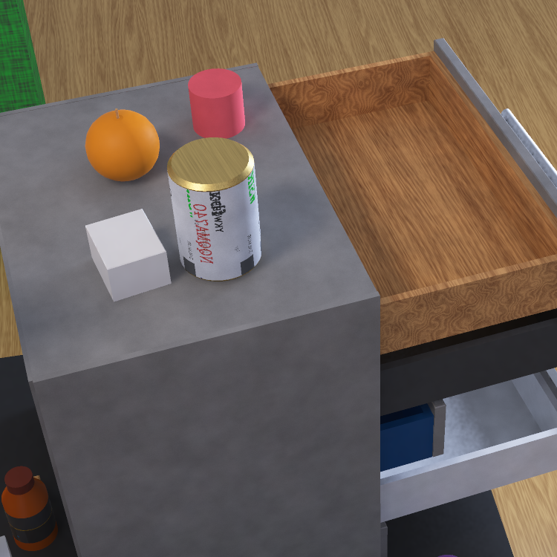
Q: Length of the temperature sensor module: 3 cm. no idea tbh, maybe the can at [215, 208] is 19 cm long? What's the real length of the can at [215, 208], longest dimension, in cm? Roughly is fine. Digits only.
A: 13
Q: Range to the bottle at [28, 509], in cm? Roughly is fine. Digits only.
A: 137
